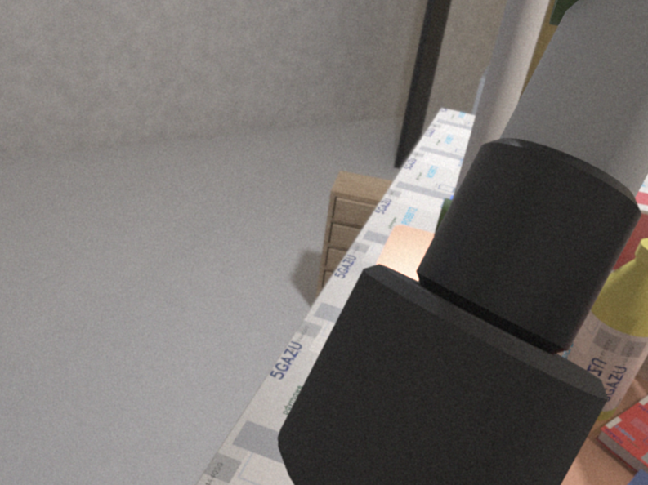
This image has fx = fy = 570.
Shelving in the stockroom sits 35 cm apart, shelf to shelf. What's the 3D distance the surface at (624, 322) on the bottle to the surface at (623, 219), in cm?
About 43.5 cm.
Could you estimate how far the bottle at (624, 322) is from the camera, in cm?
About 51.8 cm.
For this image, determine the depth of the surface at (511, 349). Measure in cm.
About 12.6 cm.
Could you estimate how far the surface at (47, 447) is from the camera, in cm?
About 144.8 cm.
